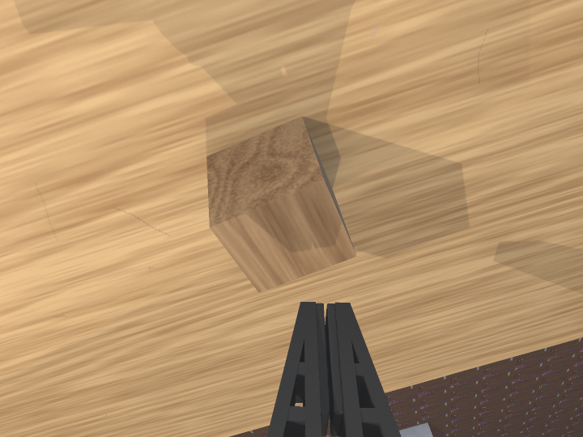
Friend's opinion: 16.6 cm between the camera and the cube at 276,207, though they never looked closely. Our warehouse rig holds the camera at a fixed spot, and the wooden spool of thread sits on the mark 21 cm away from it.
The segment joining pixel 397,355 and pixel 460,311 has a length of 4.9 cm.
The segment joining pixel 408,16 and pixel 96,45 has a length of 8.9 cm.
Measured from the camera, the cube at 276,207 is 12.5 cm away.
